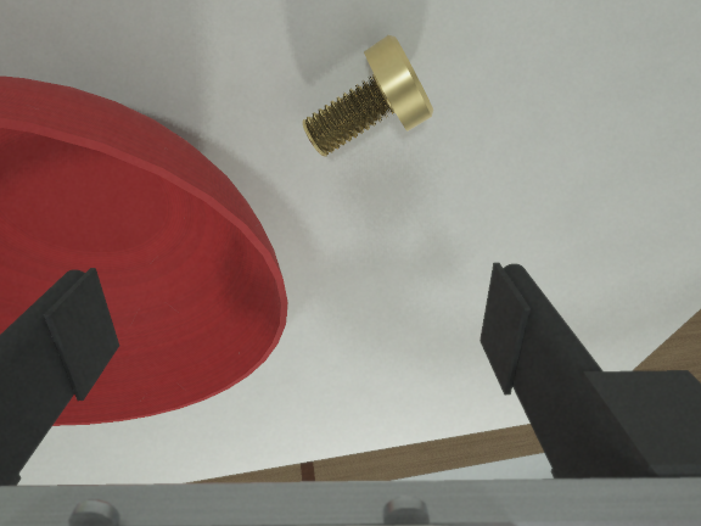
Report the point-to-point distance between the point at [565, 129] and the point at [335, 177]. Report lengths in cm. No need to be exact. about 13cm
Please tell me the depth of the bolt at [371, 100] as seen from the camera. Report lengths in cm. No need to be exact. about 19cm
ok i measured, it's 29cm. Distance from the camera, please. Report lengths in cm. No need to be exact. 29cm
